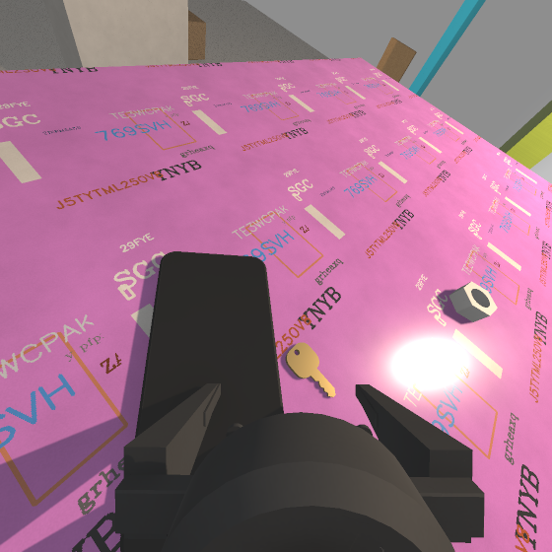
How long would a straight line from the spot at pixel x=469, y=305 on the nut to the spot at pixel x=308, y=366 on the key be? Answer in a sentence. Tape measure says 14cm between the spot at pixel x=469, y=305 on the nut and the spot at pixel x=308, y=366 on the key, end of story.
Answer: No need to estimate: it's 14cm.
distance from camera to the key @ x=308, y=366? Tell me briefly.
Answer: 13.2cm.
